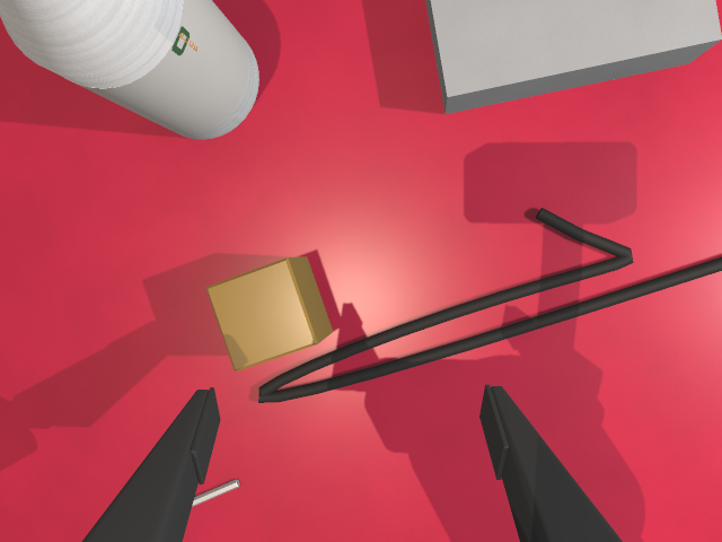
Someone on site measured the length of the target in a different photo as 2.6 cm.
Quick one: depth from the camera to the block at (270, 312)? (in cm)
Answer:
Around 22 cm.
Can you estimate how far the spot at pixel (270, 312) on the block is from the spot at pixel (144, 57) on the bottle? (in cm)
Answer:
Around 10.4 cm.
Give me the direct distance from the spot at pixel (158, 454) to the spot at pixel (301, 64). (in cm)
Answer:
Around 19.6 cm.
